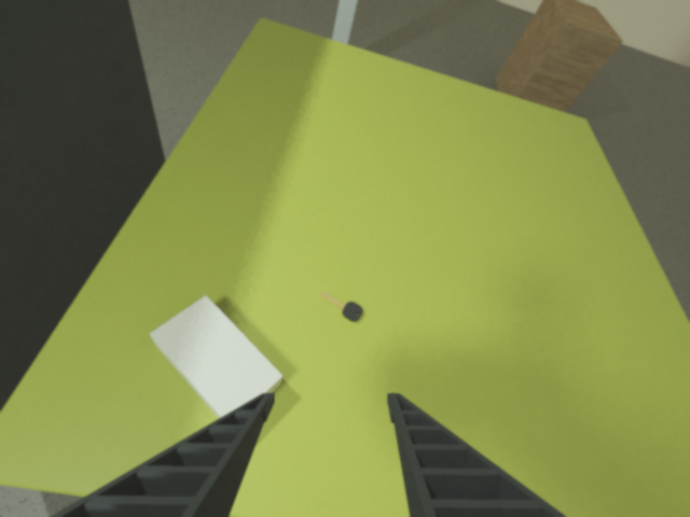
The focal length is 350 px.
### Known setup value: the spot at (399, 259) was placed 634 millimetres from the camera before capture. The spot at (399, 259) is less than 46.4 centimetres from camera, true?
No.

